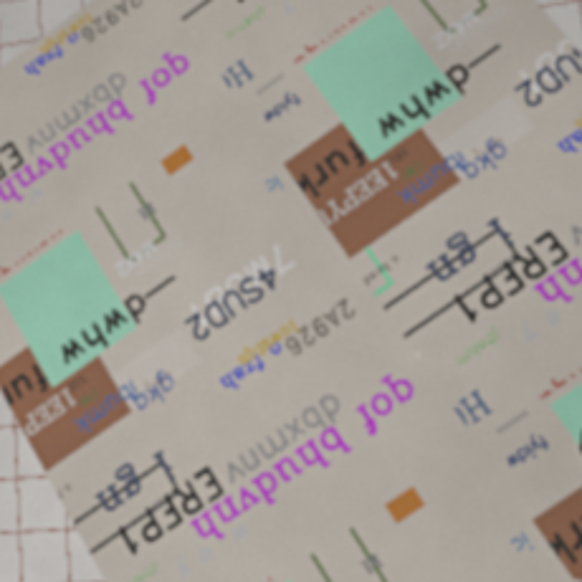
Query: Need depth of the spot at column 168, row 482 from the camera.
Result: approximately 9.3 in
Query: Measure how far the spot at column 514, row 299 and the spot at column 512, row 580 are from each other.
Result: approximately 3 in
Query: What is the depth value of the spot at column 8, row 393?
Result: approximately 9.6 in
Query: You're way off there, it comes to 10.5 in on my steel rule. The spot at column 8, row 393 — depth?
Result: 10.5 in
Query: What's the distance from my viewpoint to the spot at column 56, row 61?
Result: approximately 10.3 in
